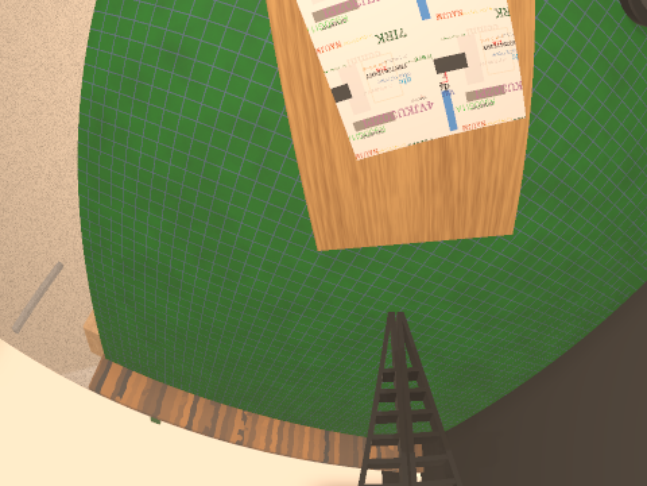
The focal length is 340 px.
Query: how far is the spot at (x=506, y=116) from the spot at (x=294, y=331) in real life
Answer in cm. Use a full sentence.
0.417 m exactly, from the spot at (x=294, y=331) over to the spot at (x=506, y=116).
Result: The distance from the spot at (x=294, y=331) to the spot at (x=506, y=116) is 41.7 cm.
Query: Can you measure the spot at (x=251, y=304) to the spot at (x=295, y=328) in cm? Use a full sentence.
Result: The direct distance between the spot at (x=251, y=304) and the spot at (x=295, y=328) works out to 8 cm.
